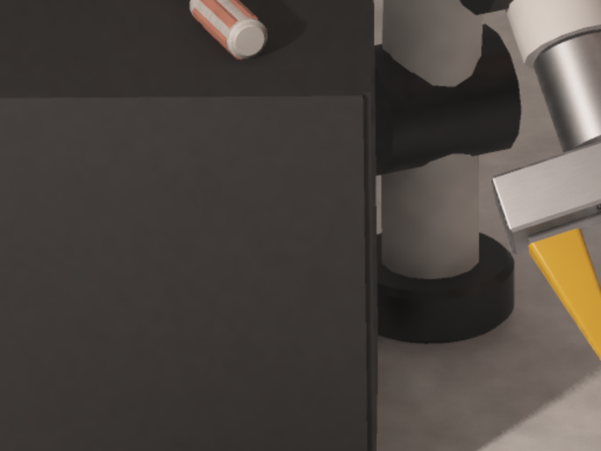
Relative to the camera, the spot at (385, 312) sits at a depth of 3.05 metres.
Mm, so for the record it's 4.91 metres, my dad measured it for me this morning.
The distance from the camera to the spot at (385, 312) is 4.91 metres.
